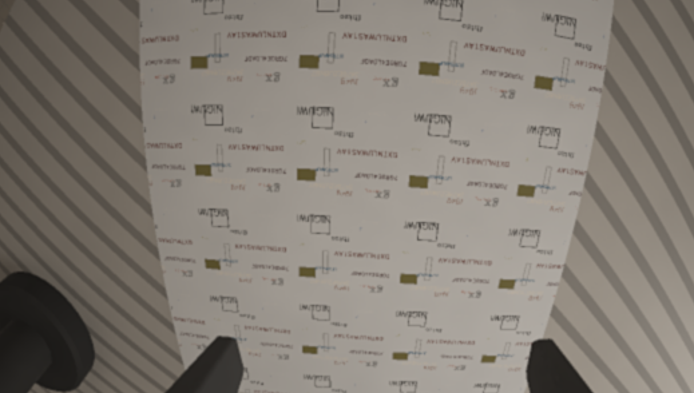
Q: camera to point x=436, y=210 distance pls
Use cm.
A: Estimated at 19.8 cm.
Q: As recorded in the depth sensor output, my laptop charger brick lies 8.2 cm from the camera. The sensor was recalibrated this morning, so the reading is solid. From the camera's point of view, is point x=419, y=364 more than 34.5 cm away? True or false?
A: False.
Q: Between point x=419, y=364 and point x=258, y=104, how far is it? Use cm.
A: About 16 cm.
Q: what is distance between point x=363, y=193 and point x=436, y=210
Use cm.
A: Estimated: 3.4 cm.
